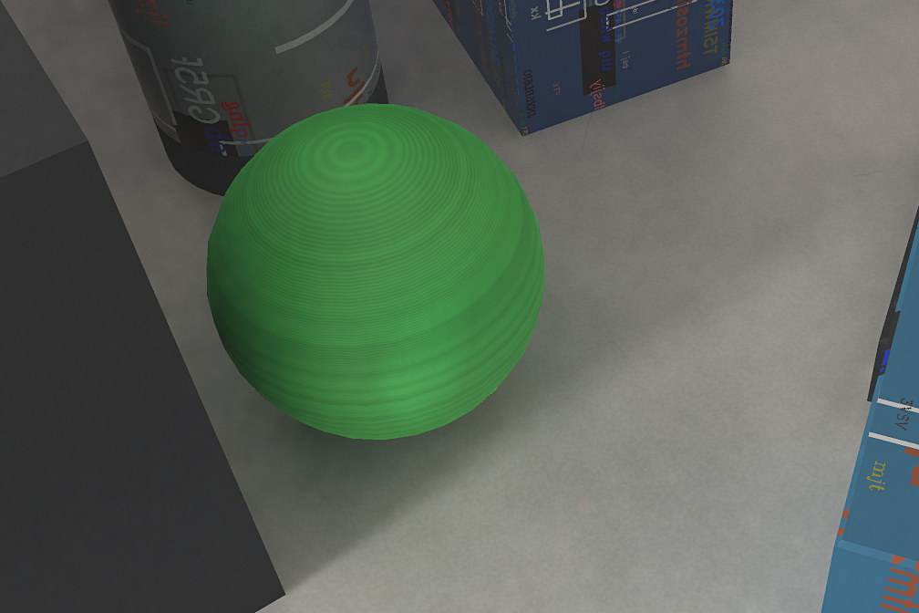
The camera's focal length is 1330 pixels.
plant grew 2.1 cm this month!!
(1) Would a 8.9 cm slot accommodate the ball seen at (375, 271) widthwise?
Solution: yep
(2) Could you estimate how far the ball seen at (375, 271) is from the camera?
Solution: approx. 23.3 cm
